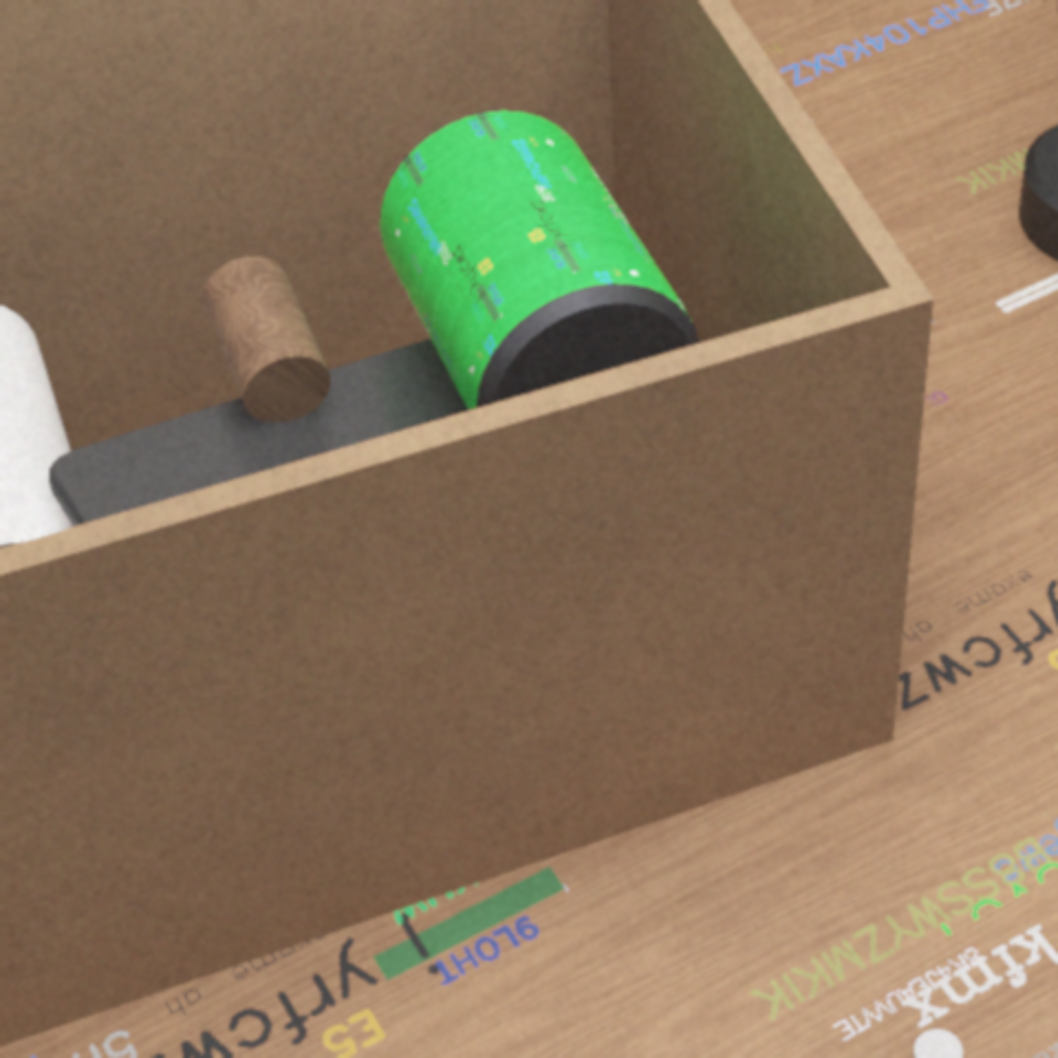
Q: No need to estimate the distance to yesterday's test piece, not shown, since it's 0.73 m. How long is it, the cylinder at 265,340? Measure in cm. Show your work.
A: Depth ≈ 80.7 cm
Opposite edges: (231, 261), (299, 417)
Size in the image = √((299 - 231)² + (417 - 261)²) = 170 px
Focal length ≈ 2490 px
Real size = depth × size in the image / focal length = 80.7 × 170 / 2490 = 5.5 cm
